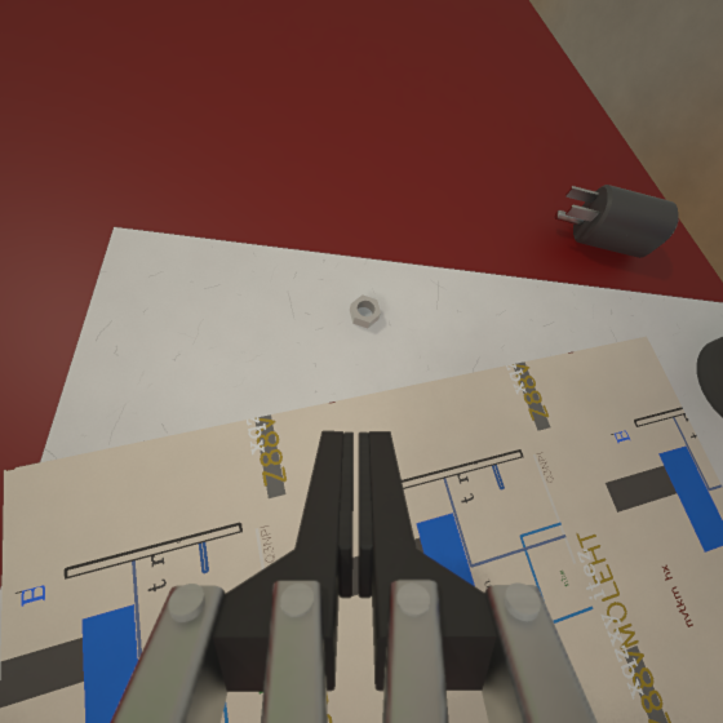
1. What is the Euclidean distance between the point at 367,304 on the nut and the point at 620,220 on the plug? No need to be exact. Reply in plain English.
About 0.14 m apart.
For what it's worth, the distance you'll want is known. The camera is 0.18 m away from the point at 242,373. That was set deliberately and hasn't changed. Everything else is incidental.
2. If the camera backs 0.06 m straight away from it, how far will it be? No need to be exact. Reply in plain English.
That comes to 0.24 m.
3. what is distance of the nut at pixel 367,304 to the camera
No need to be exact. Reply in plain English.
Depth: 0.2 m.
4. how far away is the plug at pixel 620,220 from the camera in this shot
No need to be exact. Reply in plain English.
The camera is 0.21 m from the plug at pixel 620,220.
